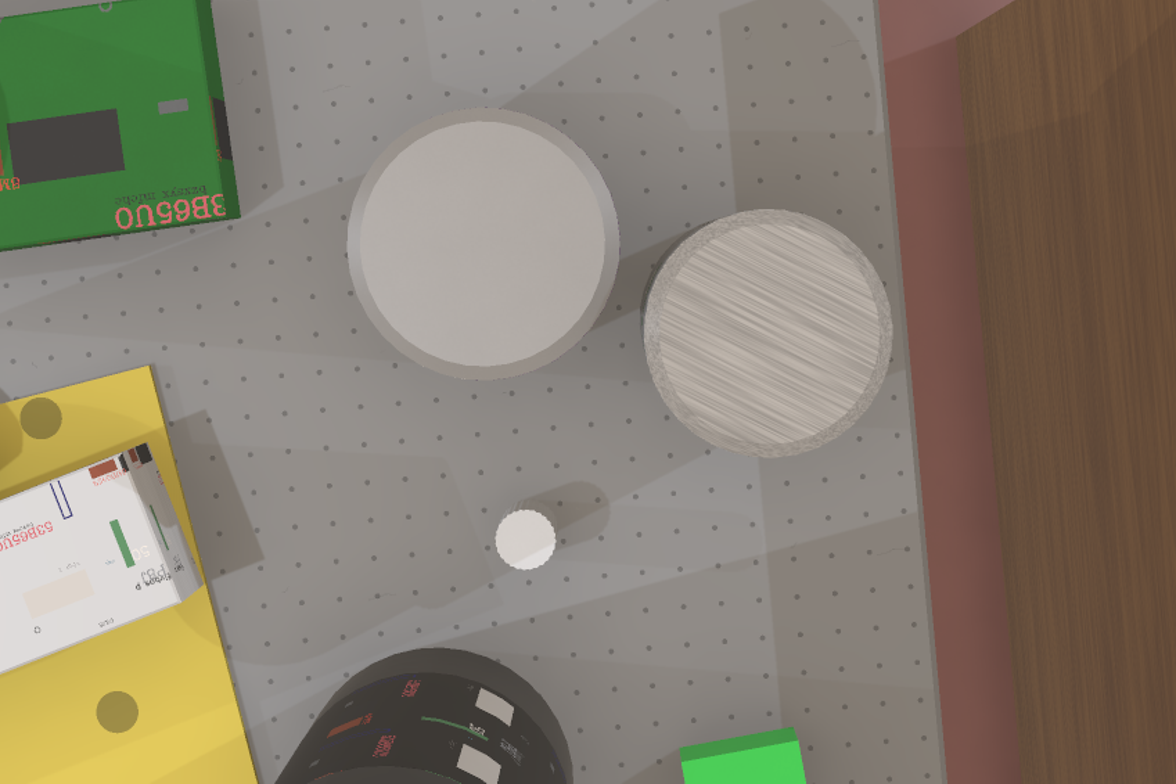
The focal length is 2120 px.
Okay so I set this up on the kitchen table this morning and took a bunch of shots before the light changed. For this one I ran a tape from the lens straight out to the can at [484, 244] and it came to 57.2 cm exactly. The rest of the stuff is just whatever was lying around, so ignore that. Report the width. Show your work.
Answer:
Depth = 57.2 cm, as given
Edge pixels: (361, 304), (604, 183)
Span in the image = sqrt((604 - 361)**2 + (304 - 183)**2) = 271 px
Actual span = depth * span in the image / focal length = 57.2 * 271 / 2120 = 7.3 cm
